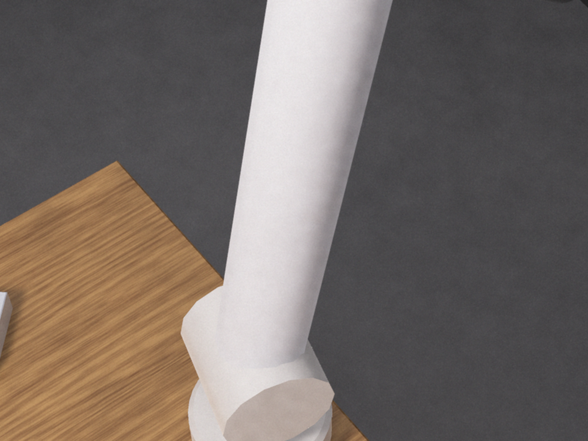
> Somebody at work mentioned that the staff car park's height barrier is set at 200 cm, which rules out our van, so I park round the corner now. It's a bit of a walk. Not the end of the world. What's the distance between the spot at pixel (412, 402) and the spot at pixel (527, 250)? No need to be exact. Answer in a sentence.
I get 32 cm.
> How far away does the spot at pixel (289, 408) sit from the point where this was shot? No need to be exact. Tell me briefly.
Estimated at 80 cm.
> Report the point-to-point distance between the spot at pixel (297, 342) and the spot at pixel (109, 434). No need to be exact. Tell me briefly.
About 20 cm apart.
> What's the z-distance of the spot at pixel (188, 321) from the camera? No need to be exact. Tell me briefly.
82 cm.
